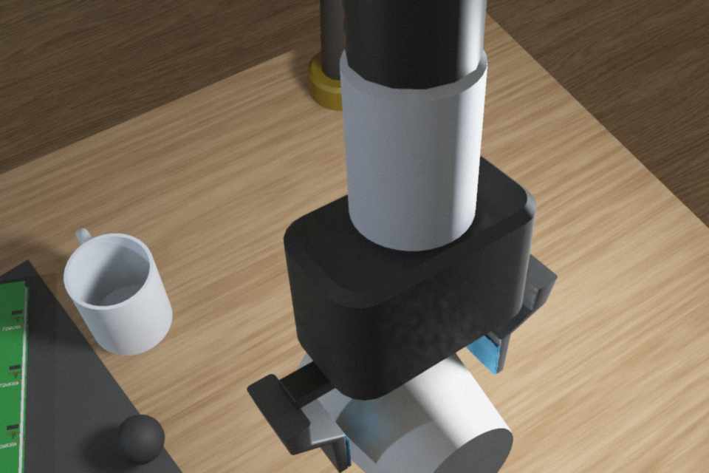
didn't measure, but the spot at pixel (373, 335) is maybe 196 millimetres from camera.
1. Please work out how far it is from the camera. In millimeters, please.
268 millimetres.
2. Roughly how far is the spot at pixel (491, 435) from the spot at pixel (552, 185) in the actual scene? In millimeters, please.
519 millimetres.
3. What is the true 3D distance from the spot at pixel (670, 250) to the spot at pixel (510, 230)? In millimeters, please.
558 millimetres.
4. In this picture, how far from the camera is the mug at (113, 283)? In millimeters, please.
728 millimetres.
